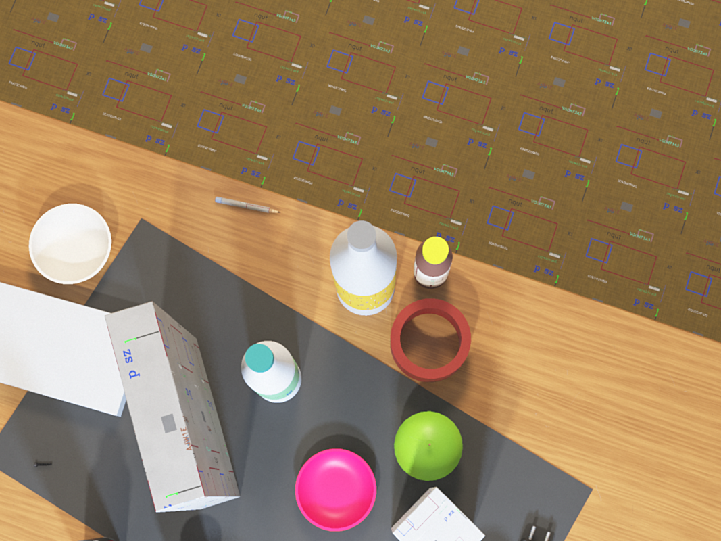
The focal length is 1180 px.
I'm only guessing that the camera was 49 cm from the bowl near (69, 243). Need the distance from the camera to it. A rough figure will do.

152 cm.

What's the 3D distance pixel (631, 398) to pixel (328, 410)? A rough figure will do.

38 cm.

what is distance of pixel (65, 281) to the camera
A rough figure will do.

149 cm.

